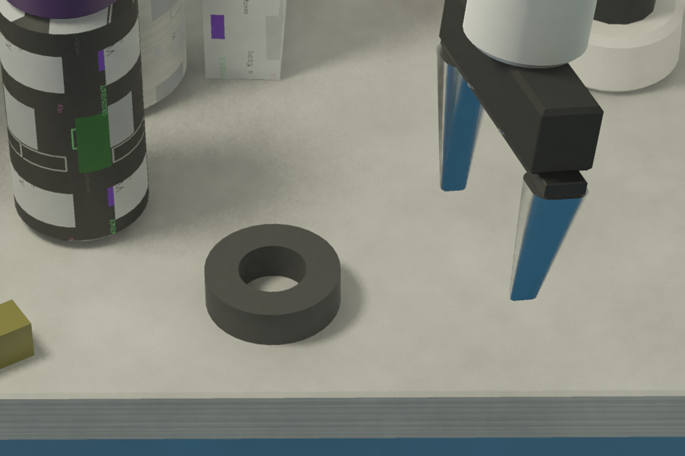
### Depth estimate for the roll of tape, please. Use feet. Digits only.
4.4

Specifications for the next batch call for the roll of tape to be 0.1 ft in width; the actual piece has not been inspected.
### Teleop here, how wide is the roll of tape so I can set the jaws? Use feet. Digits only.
0.2

